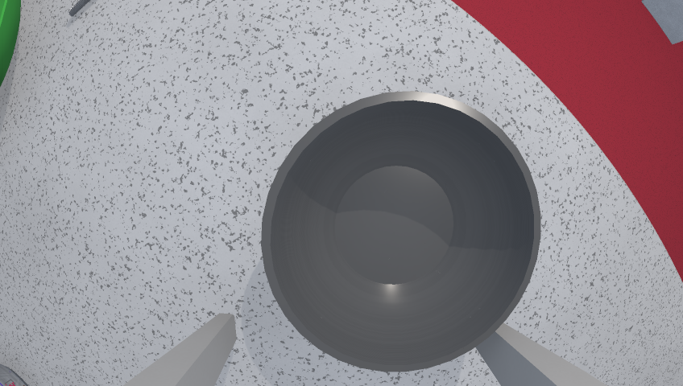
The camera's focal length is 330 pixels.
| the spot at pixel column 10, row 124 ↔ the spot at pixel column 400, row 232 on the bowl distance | 236 mm |
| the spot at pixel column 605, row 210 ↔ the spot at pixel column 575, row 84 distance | 1262 mm |
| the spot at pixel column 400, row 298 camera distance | 131 mm |
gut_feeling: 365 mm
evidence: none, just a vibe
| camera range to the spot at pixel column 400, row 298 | 131 mm |
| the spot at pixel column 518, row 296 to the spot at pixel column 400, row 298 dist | 48 mm |
